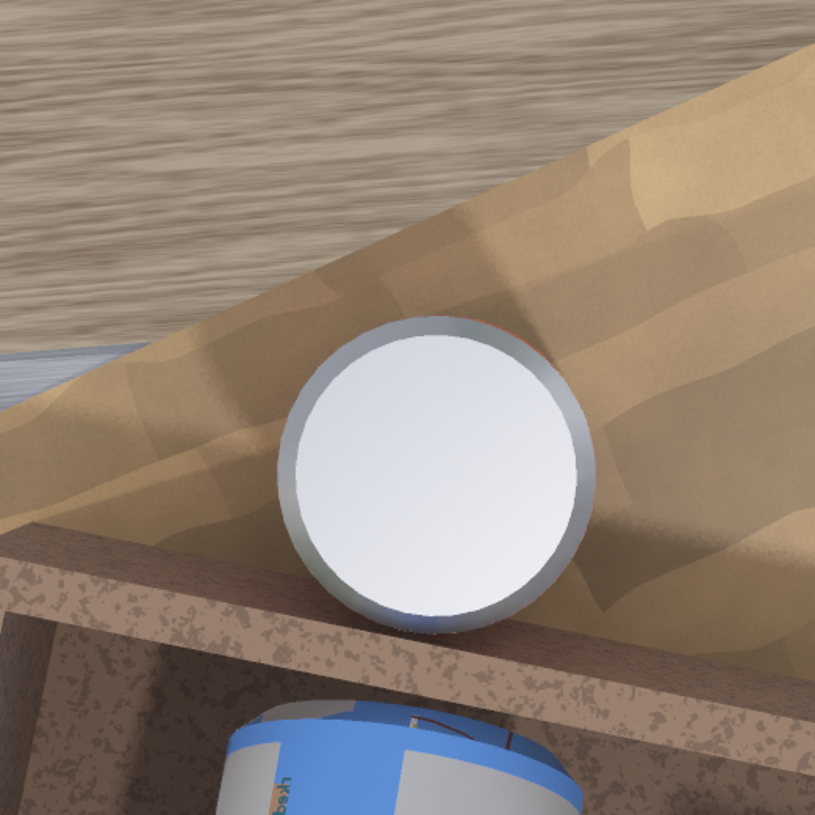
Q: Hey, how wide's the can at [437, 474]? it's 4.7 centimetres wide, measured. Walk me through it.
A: Actual size = 4.7 cm (given)
There's nothing to calculate: the width is 4.7 cm.
